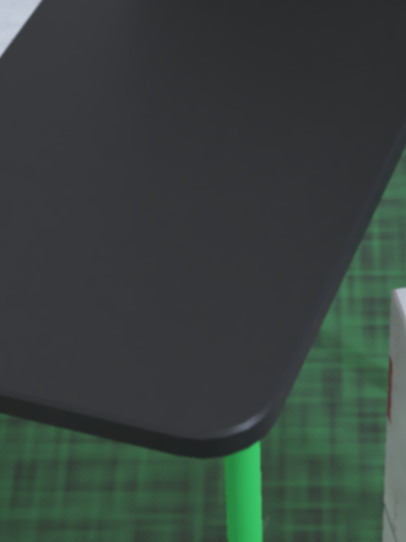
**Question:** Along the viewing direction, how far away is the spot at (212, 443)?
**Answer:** 436mm.

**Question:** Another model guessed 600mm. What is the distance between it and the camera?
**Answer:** 436mm.

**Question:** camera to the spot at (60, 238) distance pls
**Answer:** 483mm.

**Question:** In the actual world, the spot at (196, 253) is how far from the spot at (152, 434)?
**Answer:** 56mm.

